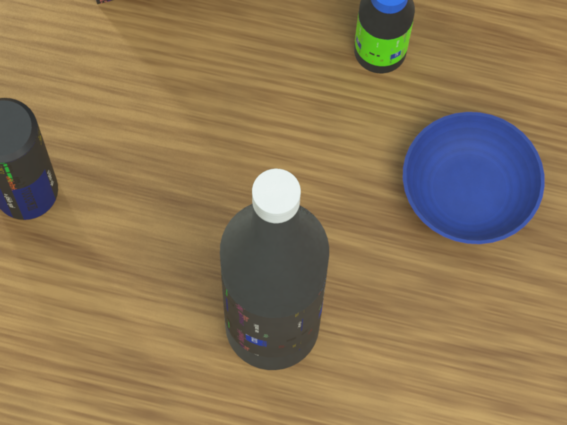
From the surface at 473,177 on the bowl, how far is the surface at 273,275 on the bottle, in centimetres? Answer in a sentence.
The vector from the surface at 473,177 on the bowl to the surface at 273,275 on the bottle has a length of 30.8 centimeters.

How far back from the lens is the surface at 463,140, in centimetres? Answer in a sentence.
The distance from the camera to the surface at 463,140 is 128.4 centimeters.

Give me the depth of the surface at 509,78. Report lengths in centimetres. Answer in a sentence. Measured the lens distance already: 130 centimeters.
In camera coordinates, the surface at 509,78 has a depth of 130 centimeters.

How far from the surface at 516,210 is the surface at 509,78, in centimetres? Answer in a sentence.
Measured in 3D, the distance from the surface at 509,78 to the surface at 516,210 is 12.4 centimeters.

